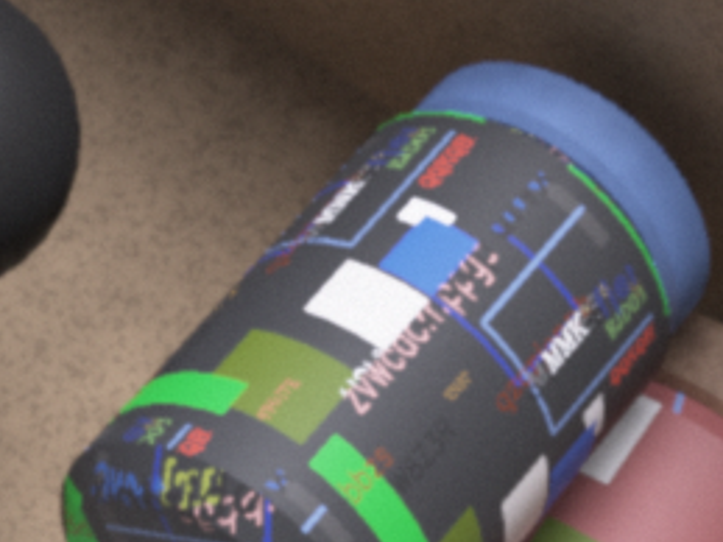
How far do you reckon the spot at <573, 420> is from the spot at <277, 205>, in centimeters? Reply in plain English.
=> roughly 14cm
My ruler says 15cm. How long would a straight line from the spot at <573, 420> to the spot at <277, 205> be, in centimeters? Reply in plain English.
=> The answer is 15cm.
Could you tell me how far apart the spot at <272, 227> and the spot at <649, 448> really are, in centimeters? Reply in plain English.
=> Straight line: 12cm.
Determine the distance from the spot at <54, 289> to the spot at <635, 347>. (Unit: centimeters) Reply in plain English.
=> 16cm
